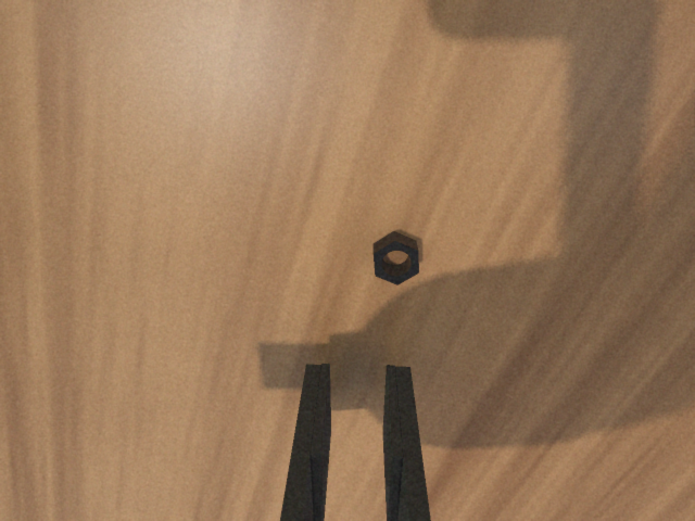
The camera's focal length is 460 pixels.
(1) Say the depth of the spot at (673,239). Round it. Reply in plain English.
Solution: Depth: 10 cm.
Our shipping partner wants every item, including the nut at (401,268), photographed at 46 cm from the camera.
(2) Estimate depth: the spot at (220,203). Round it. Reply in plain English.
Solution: Somewhere near 10 cm.
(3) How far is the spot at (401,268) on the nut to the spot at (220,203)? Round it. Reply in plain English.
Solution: Estimated: 4 cm.
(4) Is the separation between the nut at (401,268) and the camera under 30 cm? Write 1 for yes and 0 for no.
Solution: 1
